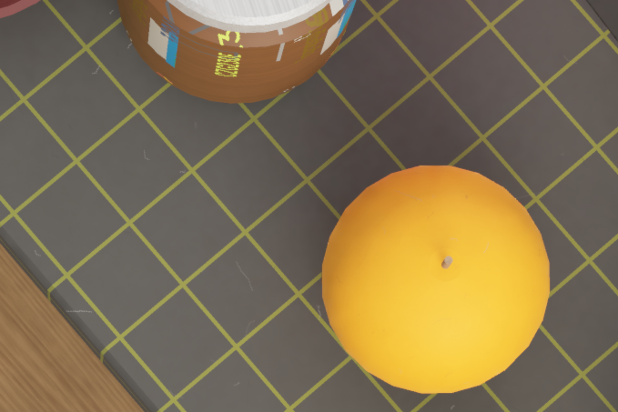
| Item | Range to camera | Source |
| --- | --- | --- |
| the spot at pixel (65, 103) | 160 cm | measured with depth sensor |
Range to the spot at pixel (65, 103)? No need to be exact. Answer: 160 cm
